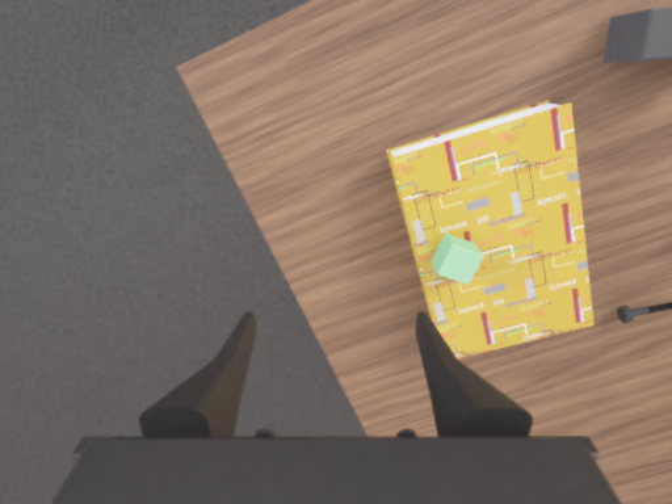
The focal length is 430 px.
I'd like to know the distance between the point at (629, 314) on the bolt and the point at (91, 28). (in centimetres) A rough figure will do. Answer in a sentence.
Going straight from the point at (629, 314) on the bolt to the point at (91, 28) covers 132 cm.
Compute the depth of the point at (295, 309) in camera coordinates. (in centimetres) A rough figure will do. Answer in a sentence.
The depth of the point at (295, 309) is 143 cm.
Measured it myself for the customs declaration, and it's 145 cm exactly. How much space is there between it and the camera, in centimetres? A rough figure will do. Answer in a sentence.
In camera coordinates, the point at (295, 309) has a depth of 145 cm.
